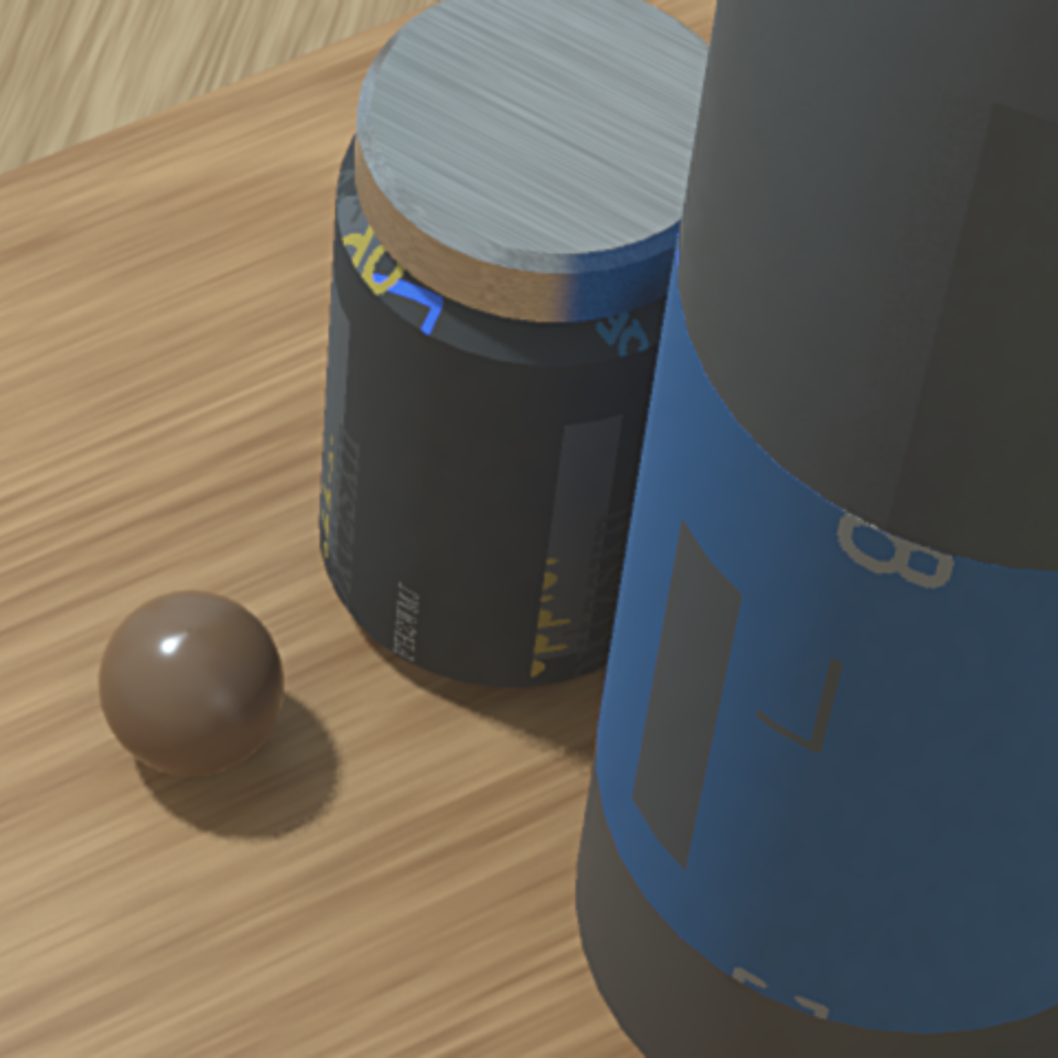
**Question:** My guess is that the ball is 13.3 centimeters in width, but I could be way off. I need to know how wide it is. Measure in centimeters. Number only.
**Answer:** 2.9

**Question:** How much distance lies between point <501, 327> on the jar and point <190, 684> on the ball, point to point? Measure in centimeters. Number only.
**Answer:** 8.2

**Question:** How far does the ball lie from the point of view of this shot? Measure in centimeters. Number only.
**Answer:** 61.6

